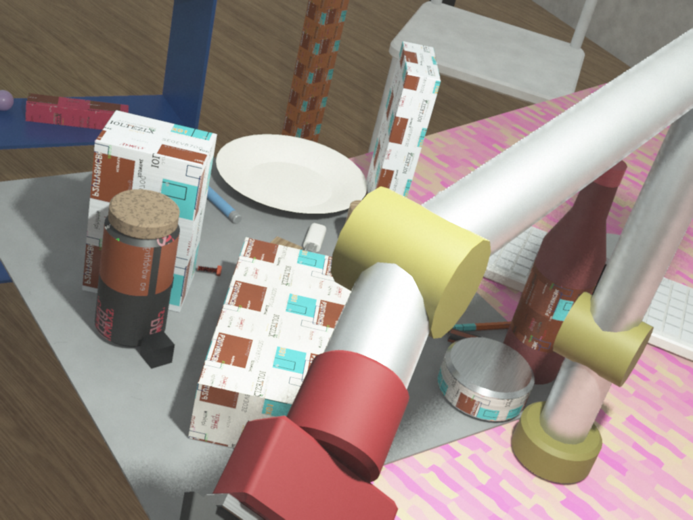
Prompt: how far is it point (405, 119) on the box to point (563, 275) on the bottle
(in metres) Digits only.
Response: 0.27

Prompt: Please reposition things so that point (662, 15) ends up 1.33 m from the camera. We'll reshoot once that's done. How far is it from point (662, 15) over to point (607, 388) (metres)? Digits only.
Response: 3.312

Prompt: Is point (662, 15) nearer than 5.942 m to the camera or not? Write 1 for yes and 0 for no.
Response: 1

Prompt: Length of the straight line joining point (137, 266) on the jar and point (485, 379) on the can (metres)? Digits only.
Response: 0.323

